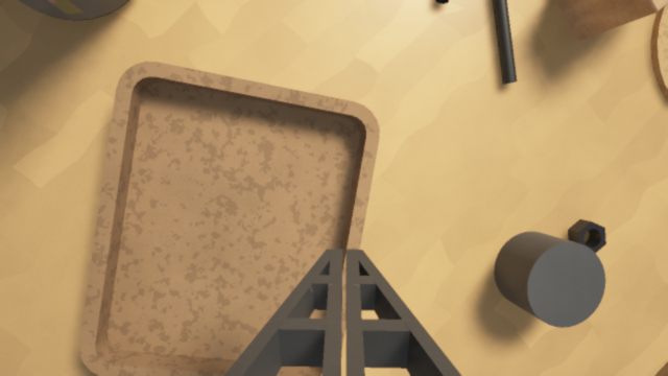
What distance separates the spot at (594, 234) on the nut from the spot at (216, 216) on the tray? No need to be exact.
About 20 cm apart.
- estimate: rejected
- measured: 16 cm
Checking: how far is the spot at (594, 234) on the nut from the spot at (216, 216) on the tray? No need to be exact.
I'll go with the given 16 cm.
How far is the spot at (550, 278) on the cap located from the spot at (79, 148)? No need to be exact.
18 cm
